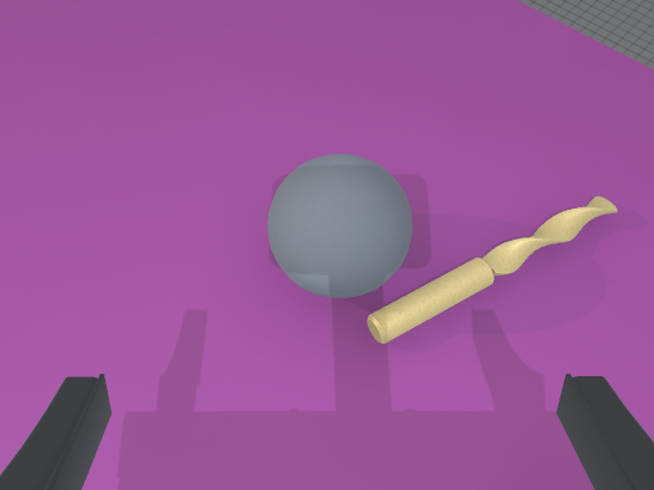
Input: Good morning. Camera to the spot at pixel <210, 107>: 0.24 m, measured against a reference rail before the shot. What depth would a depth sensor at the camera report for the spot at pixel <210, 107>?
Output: 0.24 m
